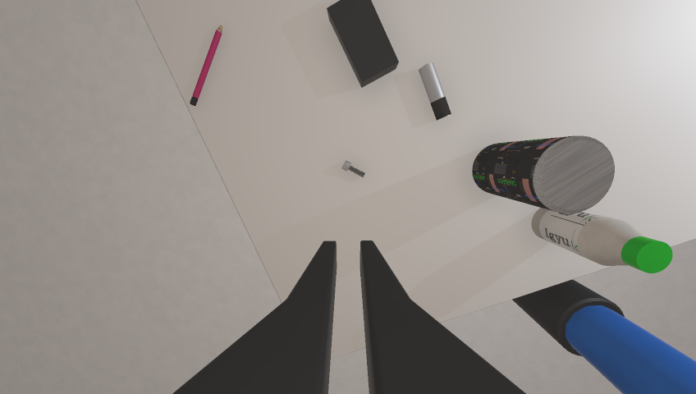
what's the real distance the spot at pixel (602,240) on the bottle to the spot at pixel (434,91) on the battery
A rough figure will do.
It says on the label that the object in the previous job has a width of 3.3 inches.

9 inches

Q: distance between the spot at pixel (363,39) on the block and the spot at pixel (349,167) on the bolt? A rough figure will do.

6 inches

